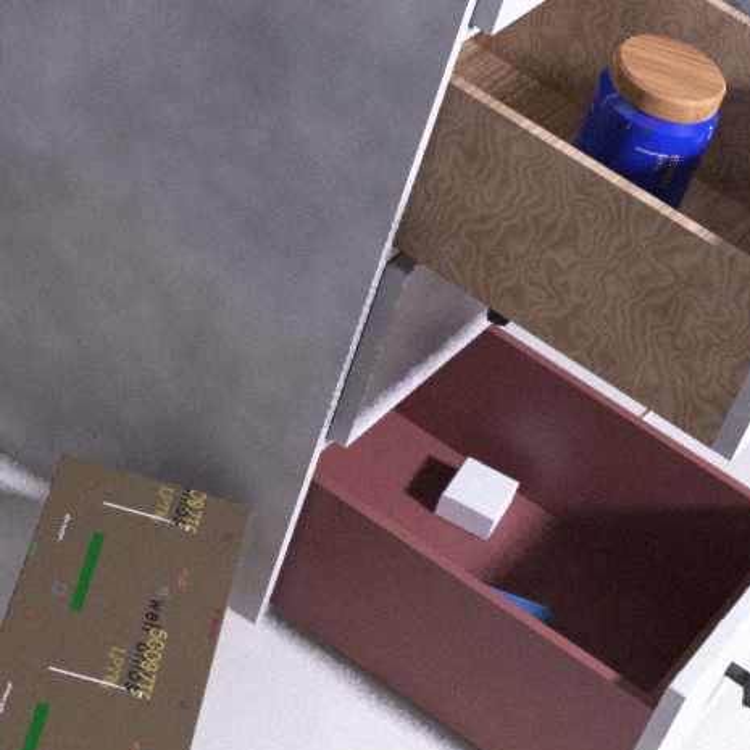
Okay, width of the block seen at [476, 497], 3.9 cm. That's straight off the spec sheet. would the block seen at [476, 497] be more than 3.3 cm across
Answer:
yes
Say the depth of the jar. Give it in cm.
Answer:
115.2
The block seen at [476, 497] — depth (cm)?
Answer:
143.4
